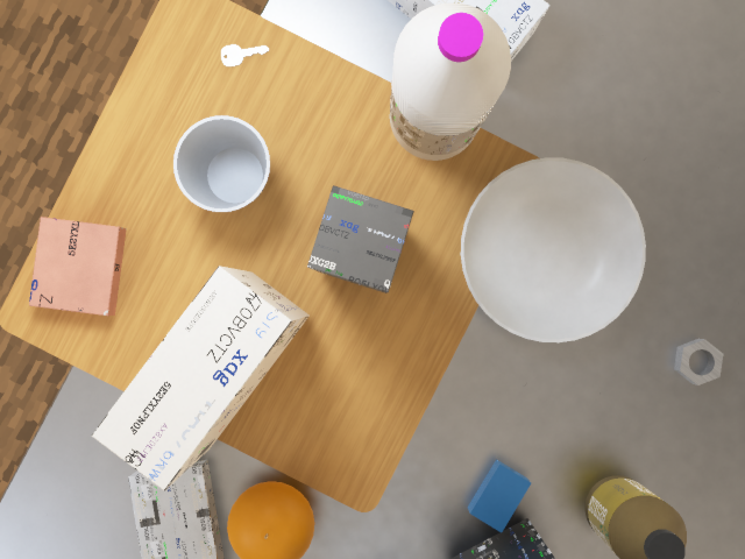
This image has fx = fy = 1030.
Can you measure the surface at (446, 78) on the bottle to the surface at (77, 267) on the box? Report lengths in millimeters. 431
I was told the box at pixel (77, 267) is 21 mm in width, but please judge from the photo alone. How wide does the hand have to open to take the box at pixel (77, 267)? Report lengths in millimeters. 79
